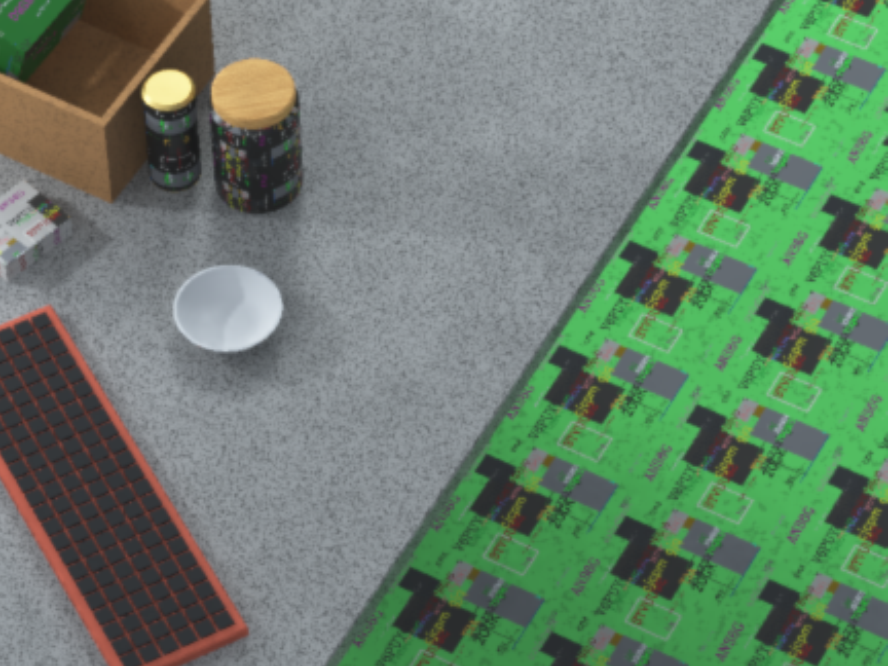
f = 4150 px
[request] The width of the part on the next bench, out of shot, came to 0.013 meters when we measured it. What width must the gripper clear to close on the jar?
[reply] 0.09 meters
